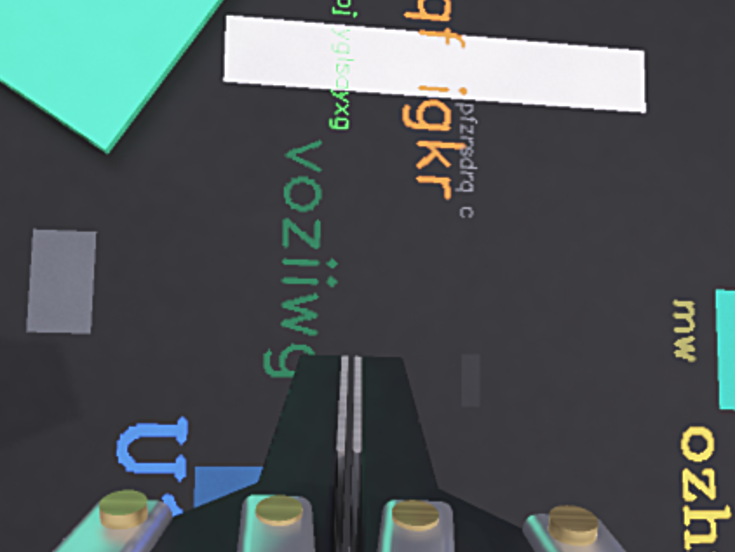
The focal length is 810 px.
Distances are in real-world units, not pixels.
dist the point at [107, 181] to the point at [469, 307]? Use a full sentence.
Measured in 3D, the distance from the point at [107, 181] to the point at [469, 307] is 10cm.
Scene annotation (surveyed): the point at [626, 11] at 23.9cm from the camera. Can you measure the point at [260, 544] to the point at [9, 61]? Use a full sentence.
Taking depth into account, the point at [260, 544] and the point at [9, 61] are 16.7cm apart.
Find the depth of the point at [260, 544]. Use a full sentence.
The distance between the lens and the point at [260, 544] is 7.3cm.
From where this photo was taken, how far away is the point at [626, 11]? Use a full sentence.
The distance from the camera to the point at [626, 11] is 23.9cm.
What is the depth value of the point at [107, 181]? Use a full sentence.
The point at [107, 181] sits 20.5cm from the camera.
